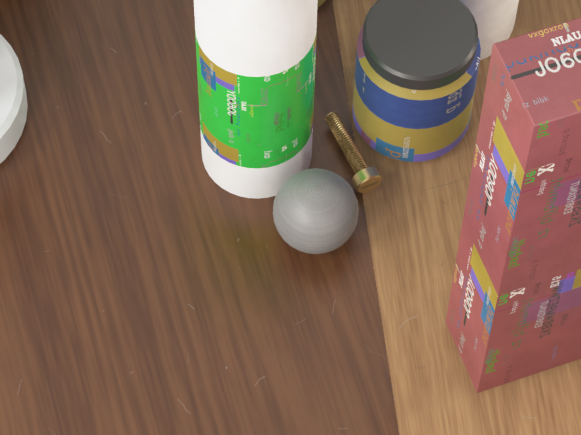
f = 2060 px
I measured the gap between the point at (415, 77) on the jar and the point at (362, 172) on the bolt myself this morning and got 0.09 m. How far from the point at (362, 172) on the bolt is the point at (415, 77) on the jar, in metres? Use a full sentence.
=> Between the point at (415, 77) on the jar and the point at (362, 172) on the bolt, the distance is 0.09 m.
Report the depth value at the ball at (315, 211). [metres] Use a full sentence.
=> The camera is separated from the ball at (315, 211) by 1.3 m.
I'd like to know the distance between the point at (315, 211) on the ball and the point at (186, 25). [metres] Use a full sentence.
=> The straight-line distance between the point at (315, 211) on the ball and the point at (186, 25) is 0.2 m.
